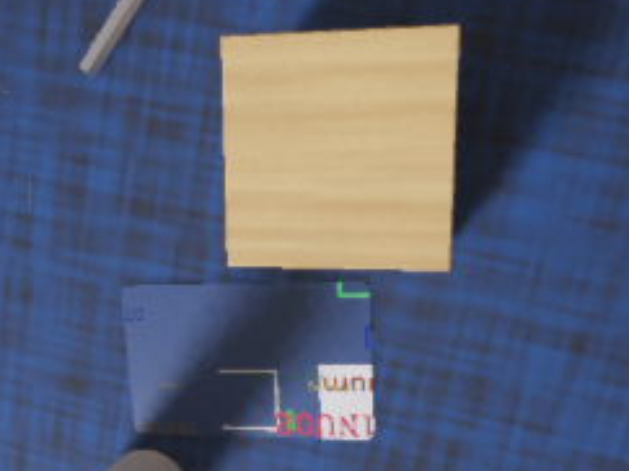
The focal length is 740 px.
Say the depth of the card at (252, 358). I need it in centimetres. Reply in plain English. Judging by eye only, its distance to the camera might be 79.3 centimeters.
Roughly 24.7 centimeters from the viewpoint.
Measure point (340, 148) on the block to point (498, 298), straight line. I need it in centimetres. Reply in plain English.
8.3 centimeters or so.
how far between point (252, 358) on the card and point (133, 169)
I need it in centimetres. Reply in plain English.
Looks like 7.5 centimeters.
